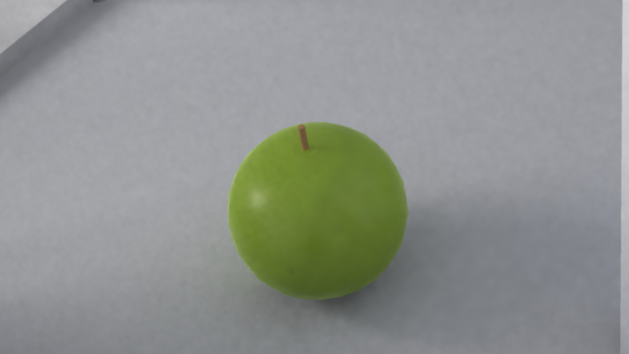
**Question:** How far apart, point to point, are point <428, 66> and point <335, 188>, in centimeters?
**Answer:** 15.5 cm

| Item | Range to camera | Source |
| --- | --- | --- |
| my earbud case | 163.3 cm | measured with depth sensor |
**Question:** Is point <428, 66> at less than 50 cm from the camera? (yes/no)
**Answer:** No

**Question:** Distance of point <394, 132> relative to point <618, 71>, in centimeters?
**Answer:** 10.3 cm

